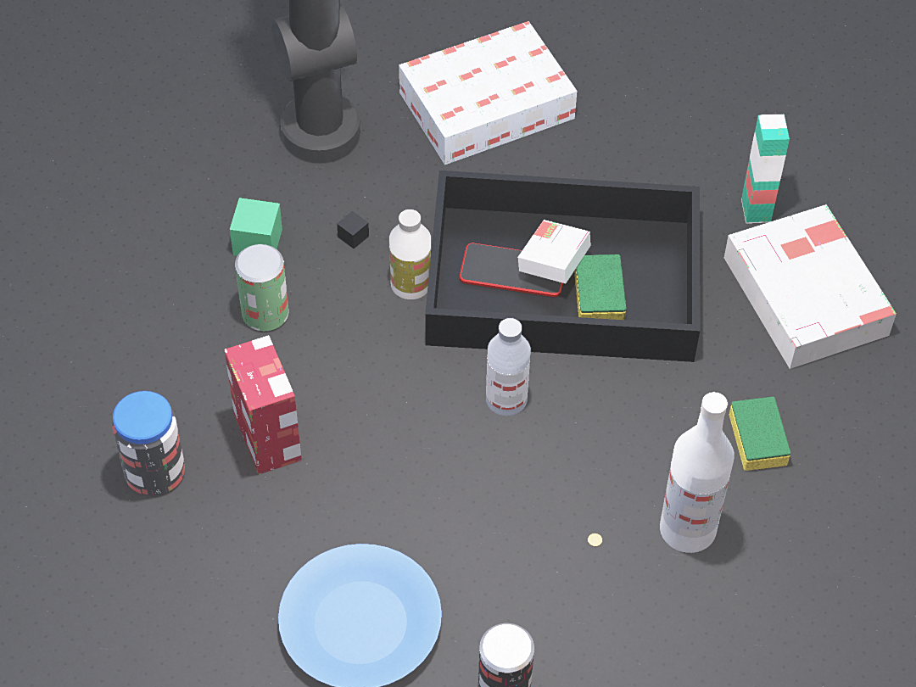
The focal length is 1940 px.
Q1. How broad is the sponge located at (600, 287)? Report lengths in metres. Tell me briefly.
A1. Somewhere near 0.07 m.

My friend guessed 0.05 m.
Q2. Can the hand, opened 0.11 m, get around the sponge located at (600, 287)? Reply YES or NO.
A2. YES

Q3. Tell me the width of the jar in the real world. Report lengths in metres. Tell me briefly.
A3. Something like 0.08 m.

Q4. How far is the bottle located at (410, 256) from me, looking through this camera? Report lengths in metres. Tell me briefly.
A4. Roughly 2.69 m from the viewpoint.

